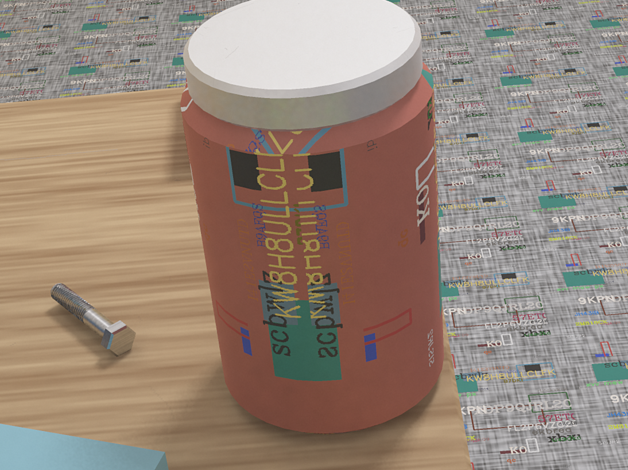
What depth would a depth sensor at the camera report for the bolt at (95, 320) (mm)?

531 millimeters

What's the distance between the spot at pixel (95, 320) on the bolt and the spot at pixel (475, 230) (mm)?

1687 millimeters

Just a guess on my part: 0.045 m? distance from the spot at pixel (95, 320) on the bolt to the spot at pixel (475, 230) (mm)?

1687 millimeters

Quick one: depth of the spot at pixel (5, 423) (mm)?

497 millimeters

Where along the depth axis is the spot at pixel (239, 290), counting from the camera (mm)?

445 millimeters

